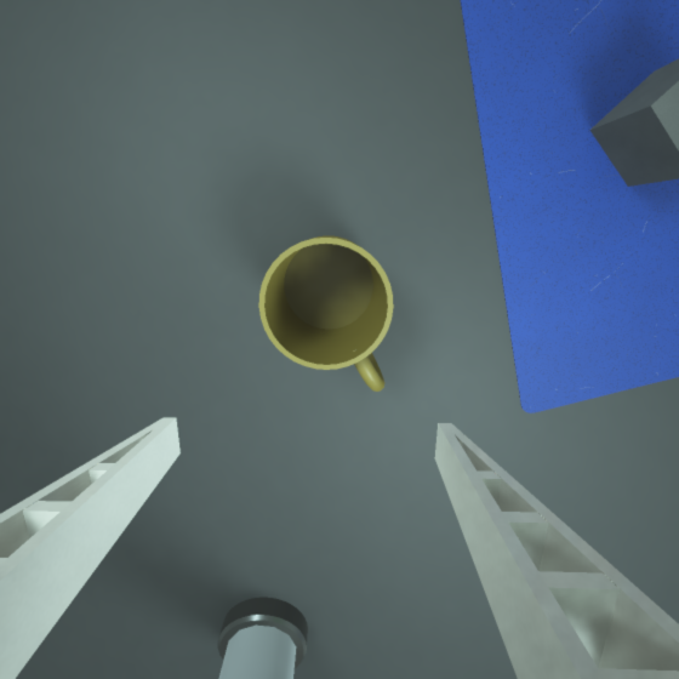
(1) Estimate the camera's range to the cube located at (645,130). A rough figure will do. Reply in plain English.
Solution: The camera is separated from the cube located at (645,130) by 22 centimetres.
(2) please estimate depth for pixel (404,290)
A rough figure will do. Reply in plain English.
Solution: The camera is separated from pixel (404,290) by 28 centimetres.
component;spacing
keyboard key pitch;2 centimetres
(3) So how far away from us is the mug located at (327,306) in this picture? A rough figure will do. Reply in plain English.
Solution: The mug located at (327,306) has a depth from the camera of 28 centimetres.
